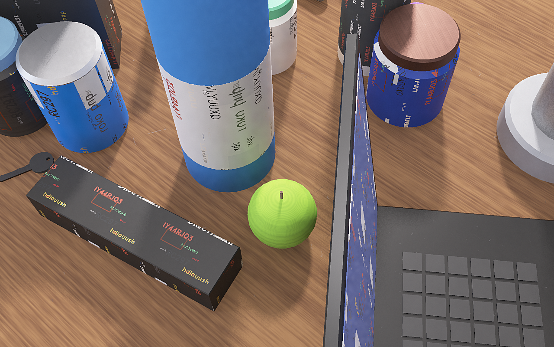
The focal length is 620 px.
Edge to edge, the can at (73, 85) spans 2.8 in.
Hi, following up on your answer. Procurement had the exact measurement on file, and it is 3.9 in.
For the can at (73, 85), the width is 3.9 in.
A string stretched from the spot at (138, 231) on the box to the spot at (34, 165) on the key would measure 8.3 in.
